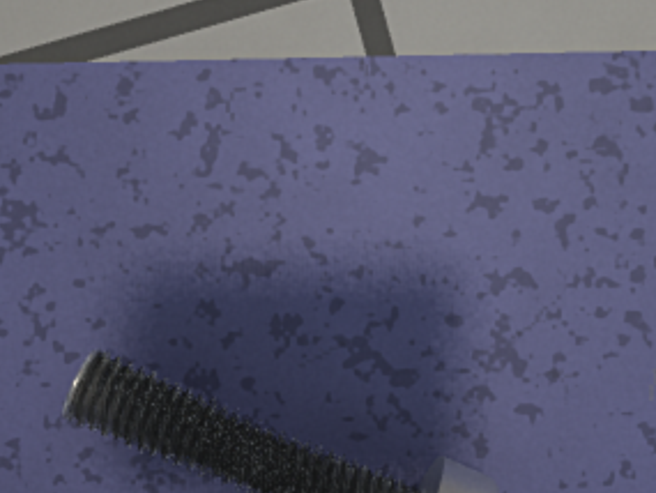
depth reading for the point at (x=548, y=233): 0.14m.
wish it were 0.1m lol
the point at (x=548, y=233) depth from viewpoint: 0.14m.
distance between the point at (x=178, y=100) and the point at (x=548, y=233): 0.05m.
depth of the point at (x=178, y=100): 0.14m.
